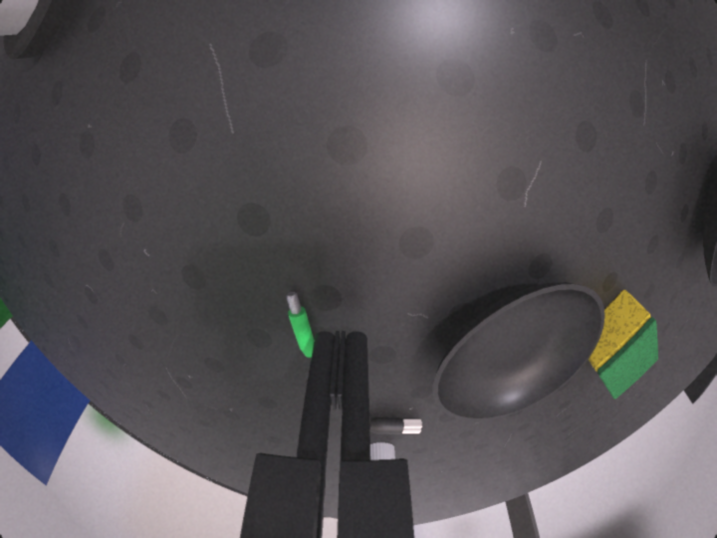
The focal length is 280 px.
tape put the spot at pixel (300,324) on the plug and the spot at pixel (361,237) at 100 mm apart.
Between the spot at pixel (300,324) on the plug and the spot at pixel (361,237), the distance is 100 mm.
